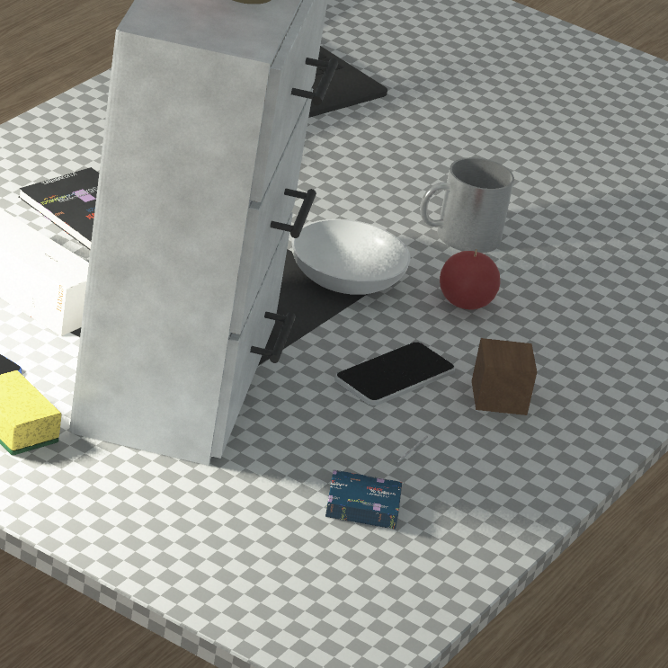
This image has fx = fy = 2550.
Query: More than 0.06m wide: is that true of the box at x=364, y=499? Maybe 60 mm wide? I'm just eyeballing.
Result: Yes
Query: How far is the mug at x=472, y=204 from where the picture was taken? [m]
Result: 3.37m
